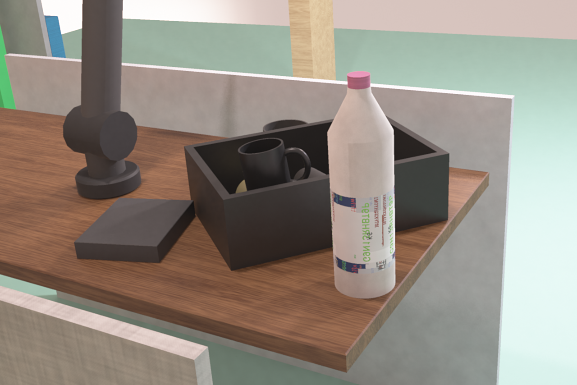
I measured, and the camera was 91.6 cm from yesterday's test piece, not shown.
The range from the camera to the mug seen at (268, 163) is 117.1 cm.
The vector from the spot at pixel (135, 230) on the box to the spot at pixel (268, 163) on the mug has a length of 25.6 cm.
